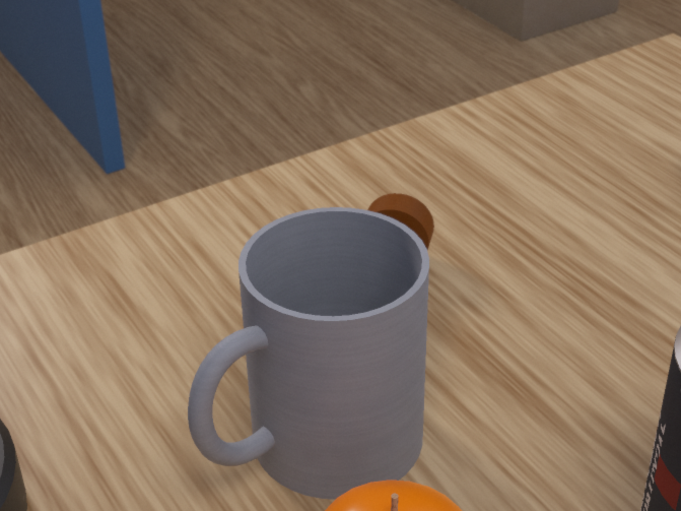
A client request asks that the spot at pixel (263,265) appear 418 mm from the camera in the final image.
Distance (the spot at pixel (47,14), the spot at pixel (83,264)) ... 1553 mm.
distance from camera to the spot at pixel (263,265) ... 513 mm.
